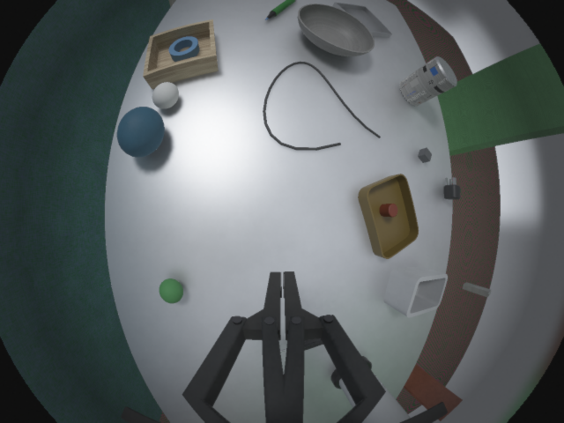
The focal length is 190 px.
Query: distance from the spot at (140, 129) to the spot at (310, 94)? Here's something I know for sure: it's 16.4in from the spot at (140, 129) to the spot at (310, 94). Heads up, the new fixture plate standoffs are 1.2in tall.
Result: 16.4in
